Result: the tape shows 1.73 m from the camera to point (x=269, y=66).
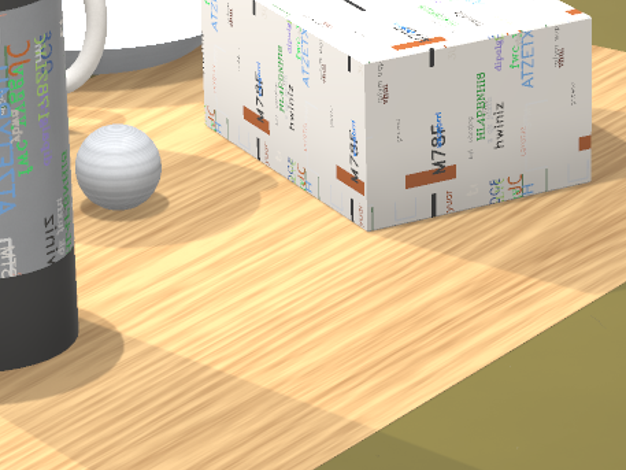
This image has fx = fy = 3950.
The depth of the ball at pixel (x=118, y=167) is 1.69 m.
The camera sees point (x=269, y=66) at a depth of 1.73 m.
